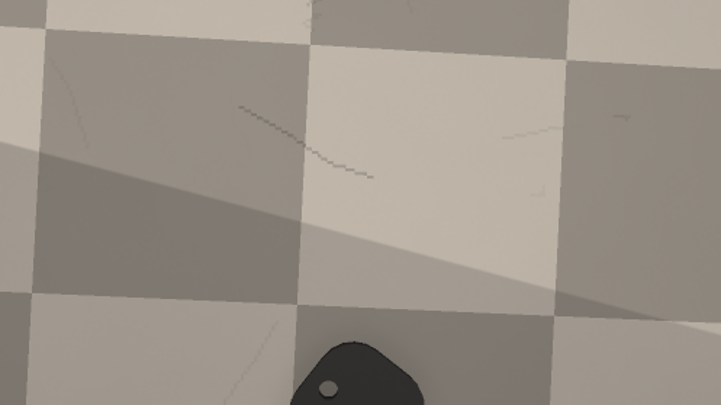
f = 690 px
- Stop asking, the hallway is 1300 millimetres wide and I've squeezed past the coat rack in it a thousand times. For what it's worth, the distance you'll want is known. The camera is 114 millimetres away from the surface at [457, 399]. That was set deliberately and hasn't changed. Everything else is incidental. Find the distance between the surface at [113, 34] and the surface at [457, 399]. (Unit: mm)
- 82 millimetres
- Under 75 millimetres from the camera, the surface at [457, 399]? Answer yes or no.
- No
